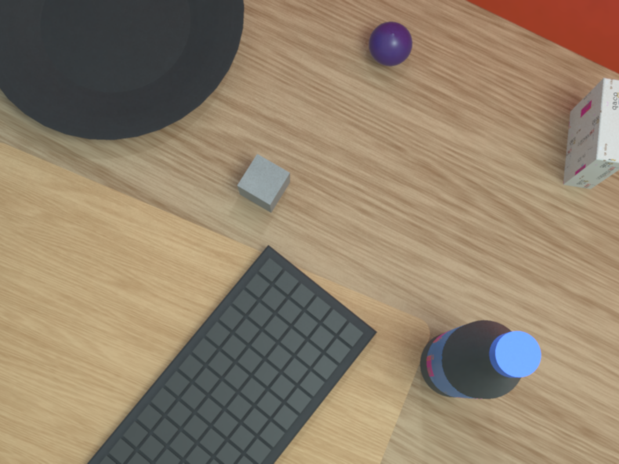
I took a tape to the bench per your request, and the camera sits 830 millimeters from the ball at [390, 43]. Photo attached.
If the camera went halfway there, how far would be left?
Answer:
It works out to 415 millimeters.
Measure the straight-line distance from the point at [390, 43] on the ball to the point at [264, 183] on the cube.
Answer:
It comes to 192 millimeters.
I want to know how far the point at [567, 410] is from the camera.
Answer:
807 millimeters.
